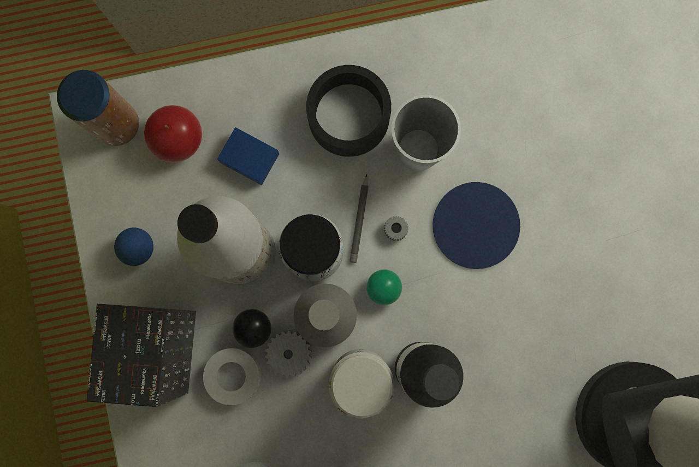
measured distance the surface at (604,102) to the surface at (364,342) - 39 cm
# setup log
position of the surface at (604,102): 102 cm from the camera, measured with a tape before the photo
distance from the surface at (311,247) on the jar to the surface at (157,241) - 21 cm
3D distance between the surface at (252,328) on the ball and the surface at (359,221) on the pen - 17 cm
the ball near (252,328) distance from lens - 95 cm
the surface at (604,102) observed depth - 102 cm
